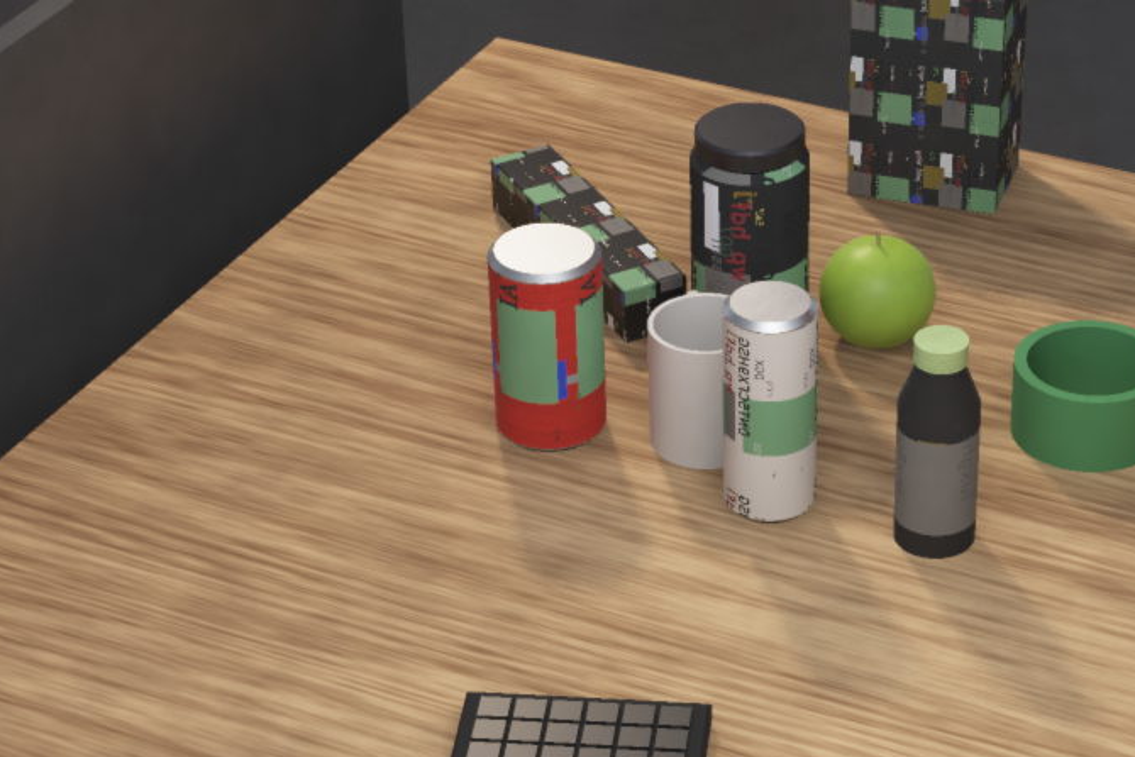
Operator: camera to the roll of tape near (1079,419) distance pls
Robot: 6.2 feet
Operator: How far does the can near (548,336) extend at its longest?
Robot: 0.4 feet
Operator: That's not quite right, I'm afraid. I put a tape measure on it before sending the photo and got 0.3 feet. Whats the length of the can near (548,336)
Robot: 0.3 feet
